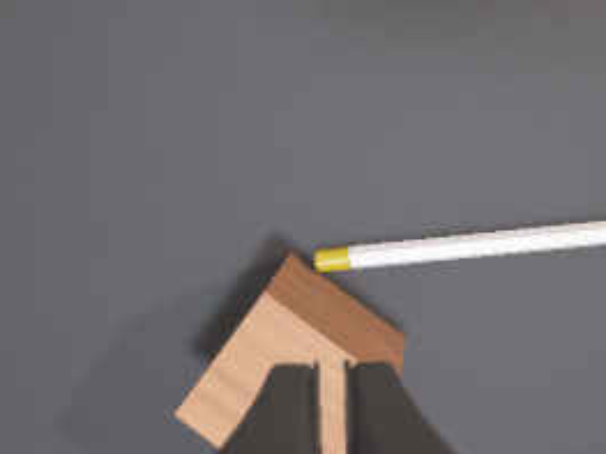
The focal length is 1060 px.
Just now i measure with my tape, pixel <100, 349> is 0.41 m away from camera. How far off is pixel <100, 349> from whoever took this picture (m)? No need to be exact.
0.41
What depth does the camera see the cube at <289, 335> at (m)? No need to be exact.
0.34
